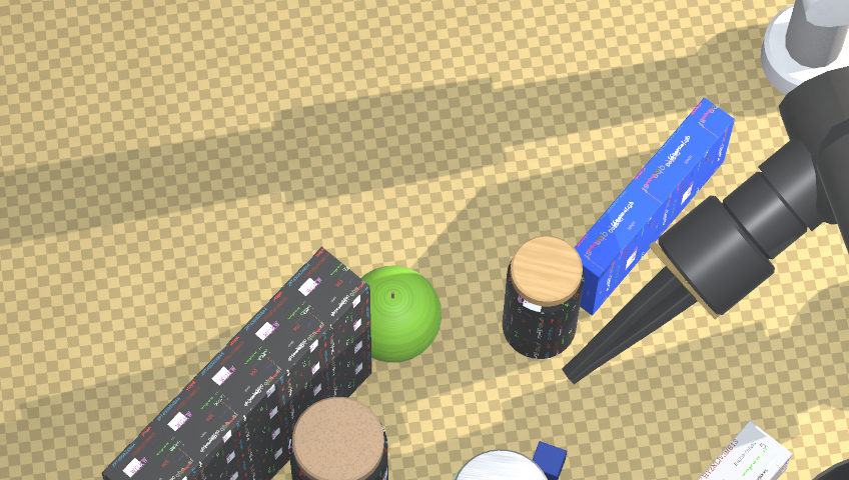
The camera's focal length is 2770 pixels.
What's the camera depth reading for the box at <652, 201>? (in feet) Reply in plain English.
Roughly 7.9 ft from the viewpoint.

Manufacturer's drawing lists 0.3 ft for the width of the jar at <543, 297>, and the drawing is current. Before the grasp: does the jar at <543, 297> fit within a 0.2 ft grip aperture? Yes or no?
No

